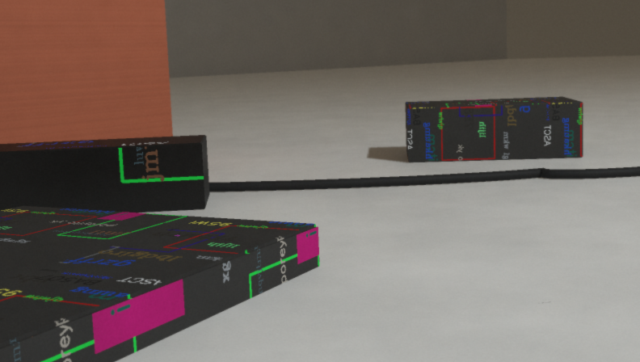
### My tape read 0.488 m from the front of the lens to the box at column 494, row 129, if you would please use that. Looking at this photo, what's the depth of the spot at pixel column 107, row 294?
0.191 m.

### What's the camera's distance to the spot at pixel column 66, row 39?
0.52 m.

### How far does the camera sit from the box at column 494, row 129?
Depth: 0.488 m.

